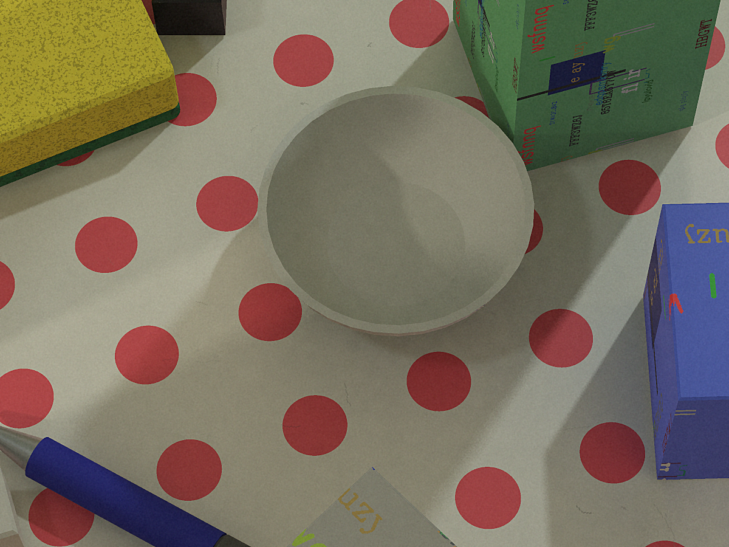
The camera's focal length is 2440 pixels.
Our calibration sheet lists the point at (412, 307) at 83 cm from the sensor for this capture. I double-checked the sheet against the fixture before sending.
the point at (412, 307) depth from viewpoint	83 cm
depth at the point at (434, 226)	84 cm
